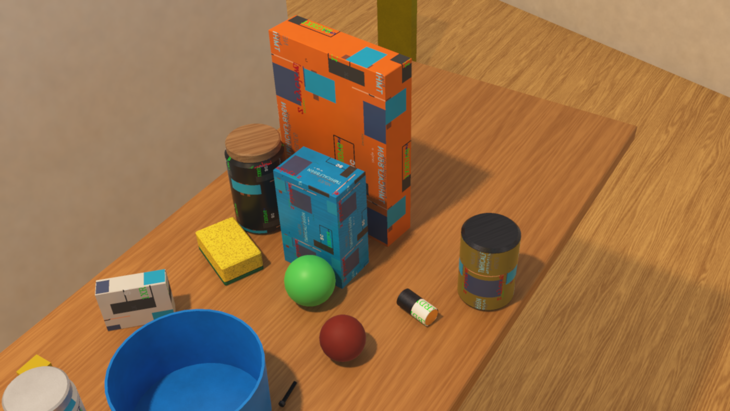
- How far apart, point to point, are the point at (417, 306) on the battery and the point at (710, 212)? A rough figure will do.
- roughly 189 centimeters
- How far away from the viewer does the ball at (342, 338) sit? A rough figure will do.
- roughly 93 centimeters
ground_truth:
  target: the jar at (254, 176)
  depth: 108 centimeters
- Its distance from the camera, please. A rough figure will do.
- 108 centimeters
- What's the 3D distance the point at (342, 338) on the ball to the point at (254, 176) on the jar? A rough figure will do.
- roughly 27 centimeters
